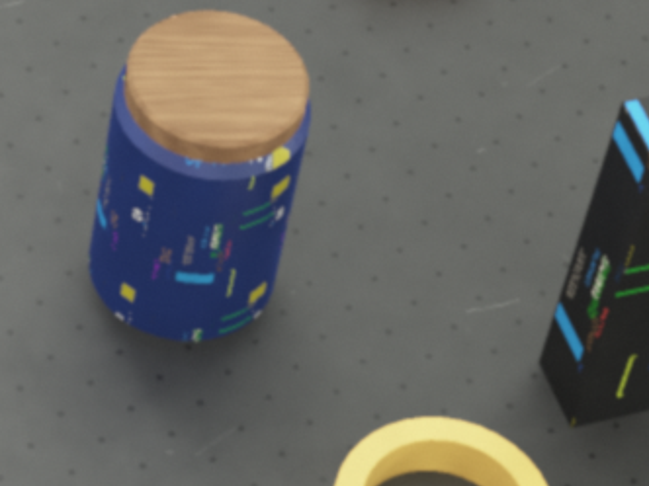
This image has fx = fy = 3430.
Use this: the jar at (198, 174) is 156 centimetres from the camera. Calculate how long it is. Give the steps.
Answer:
Depth = 156.0 cm (as stated)
Edges: (166, 336), (230, 14)
Size in pixels = sqrt((230 - 166)^2 + (336 - 14)^2) = 328 px
Physical size = depth * size in pixels / focal length = 156.0 * 328 / 3430 = 14.9 cm
